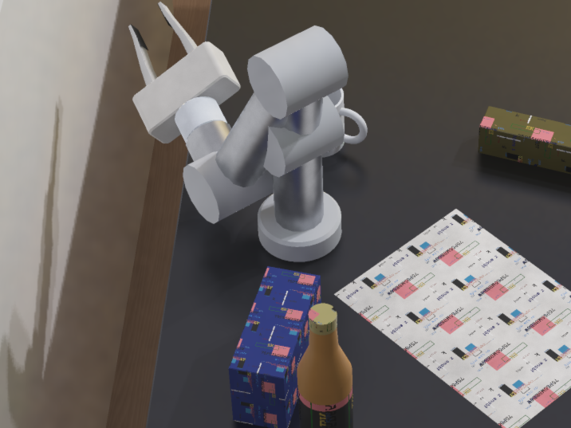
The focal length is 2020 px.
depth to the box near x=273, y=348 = 7.5 feet
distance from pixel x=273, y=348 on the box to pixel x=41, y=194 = 1.5 feet
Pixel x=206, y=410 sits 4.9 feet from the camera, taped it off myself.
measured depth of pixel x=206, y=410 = 4.9 feet
